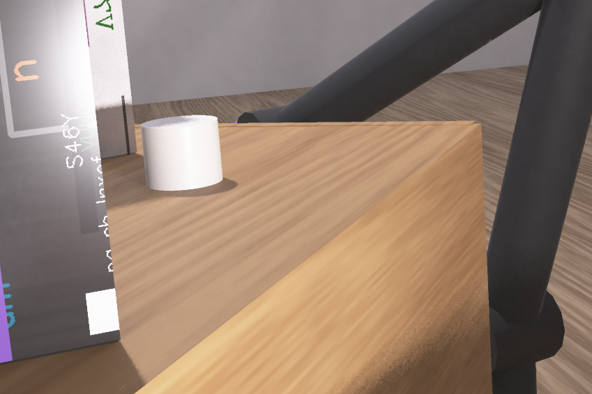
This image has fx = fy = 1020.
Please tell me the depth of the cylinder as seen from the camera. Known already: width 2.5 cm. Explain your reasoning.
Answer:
Actual span = 2.5 cm (given)
Endpoints: (144, 156), (219, 149)
Apparent span = √((219 − 144)² + (156 − 149)²) = 75 px
Depth = focal length × actual span ÷ apparent span = 1020 × 2.5 ÷ 75 = 34.0 cm
